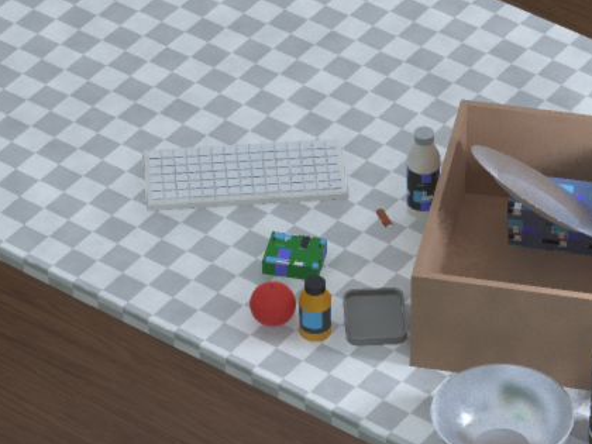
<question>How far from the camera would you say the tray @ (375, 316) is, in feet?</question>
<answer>17ft</answer>
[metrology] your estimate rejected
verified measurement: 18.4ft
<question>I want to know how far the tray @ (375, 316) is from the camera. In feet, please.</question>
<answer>18.4ft</answer>
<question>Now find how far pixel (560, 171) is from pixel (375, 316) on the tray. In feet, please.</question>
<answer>1.3ft</answer>
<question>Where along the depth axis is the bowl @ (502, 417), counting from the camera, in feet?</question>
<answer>17.8ft</answer>
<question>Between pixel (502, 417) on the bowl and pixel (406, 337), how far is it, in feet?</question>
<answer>0.8ft</answer>
